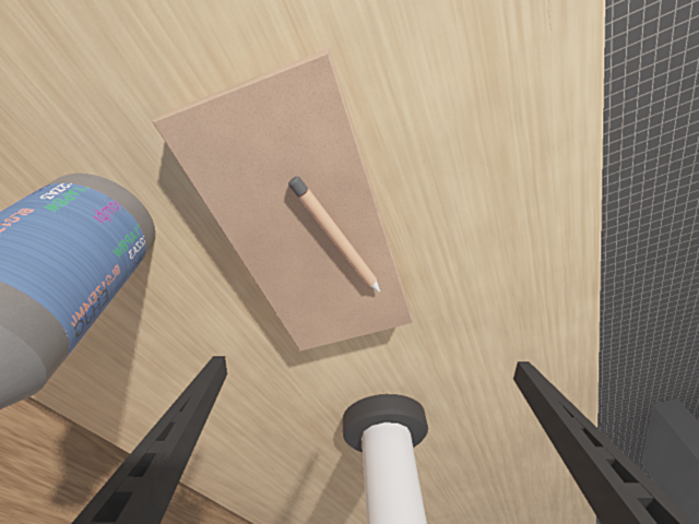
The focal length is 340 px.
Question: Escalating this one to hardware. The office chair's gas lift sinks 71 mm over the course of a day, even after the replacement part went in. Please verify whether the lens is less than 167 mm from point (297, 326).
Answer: no

